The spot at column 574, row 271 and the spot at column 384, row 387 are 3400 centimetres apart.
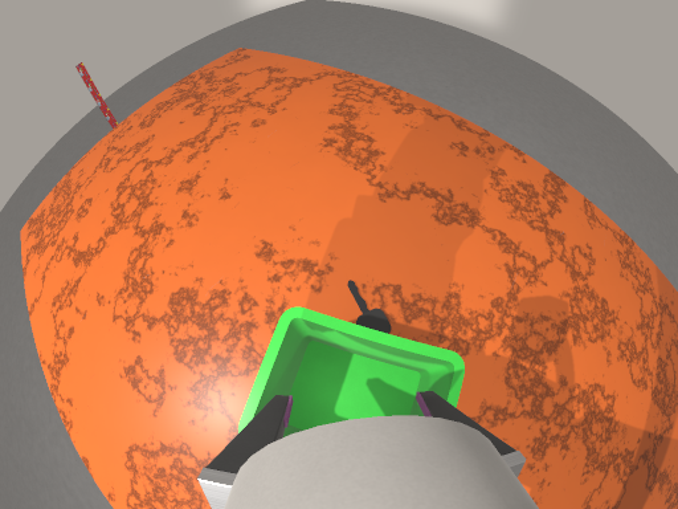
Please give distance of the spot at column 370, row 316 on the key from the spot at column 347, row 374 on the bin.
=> 5 centimetres
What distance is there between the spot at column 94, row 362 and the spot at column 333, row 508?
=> 31 centimetres
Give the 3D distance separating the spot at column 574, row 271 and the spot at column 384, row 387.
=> About 24 centimetres, going by the photo. Is 3400 centimetres a typo?
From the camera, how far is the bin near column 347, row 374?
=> 19 centimetres
